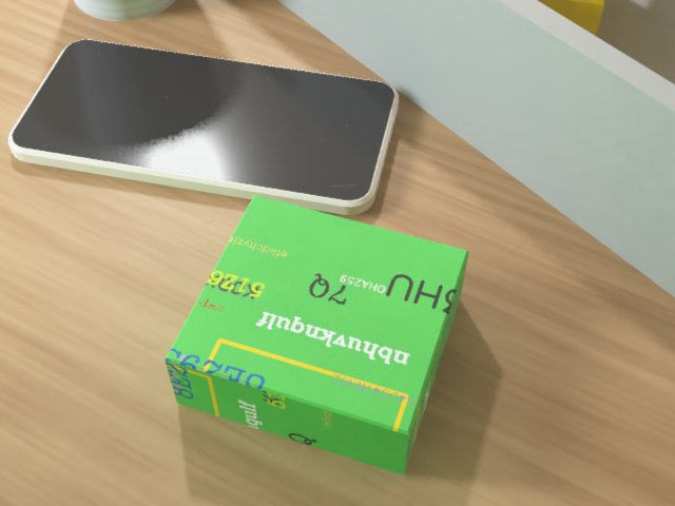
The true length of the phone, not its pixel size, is 16 cm.
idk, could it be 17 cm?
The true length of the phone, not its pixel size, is 16 cm.
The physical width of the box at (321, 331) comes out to 8 cm.
